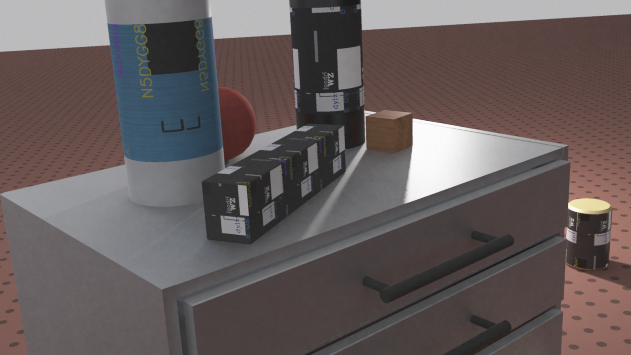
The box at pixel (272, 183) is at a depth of 57 cm.
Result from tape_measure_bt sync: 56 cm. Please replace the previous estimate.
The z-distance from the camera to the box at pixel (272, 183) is 56 cm.
